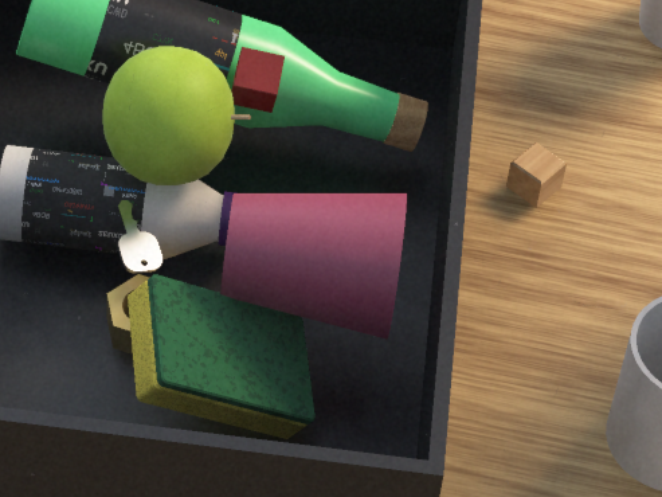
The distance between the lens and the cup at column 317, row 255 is 142cm.
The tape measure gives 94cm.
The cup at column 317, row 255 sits 94cm from the camera.
